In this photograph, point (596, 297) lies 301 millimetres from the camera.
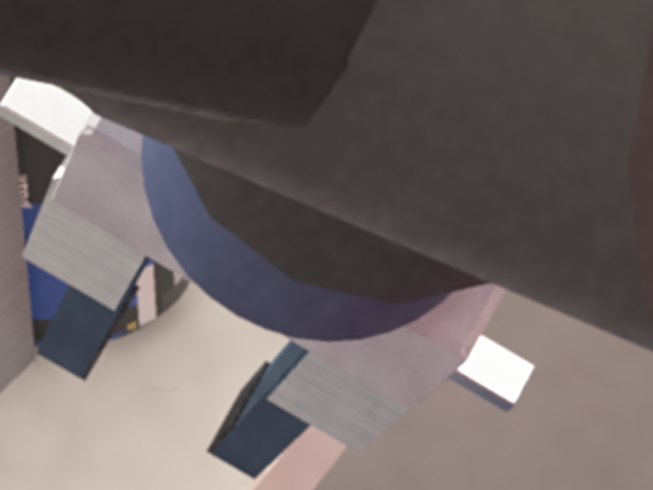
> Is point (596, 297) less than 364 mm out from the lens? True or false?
True.
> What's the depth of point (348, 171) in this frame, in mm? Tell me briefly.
314 mm.
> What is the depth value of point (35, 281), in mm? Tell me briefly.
Depth: 759 mm.
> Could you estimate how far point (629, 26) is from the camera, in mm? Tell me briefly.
274 mm.
